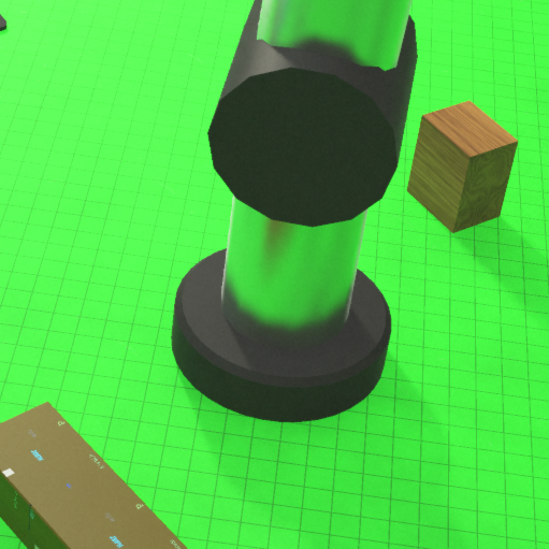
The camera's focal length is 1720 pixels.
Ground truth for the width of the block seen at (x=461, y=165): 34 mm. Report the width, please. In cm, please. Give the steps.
Physical size ~ 3.4 cm (given)
There's nothing to calculate: the width is 3.4 cm.
